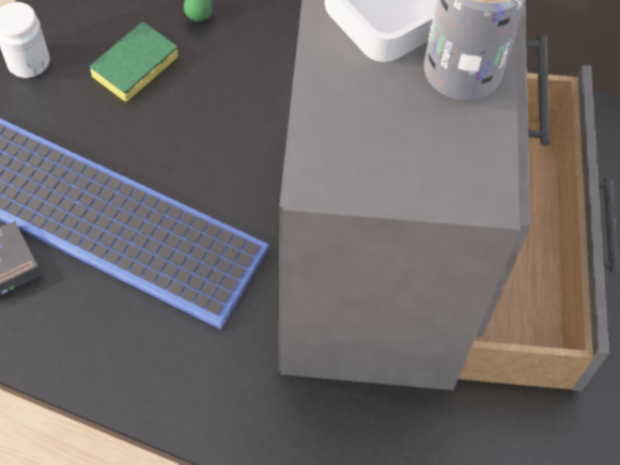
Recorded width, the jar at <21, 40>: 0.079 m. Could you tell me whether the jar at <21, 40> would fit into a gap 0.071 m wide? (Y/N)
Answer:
N
